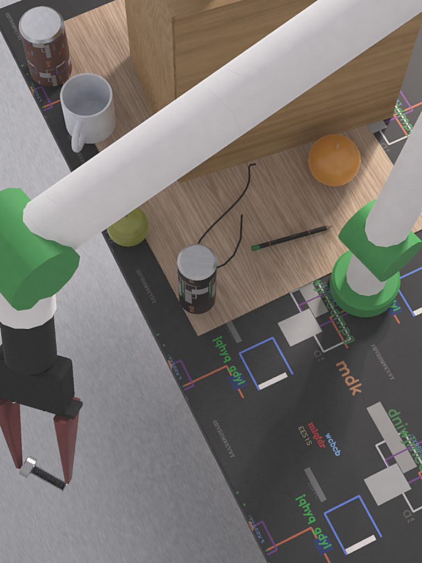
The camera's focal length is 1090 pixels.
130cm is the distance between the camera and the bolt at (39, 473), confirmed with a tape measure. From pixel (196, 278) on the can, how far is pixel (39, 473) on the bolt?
42.2cm
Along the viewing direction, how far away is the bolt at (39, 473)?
130cm
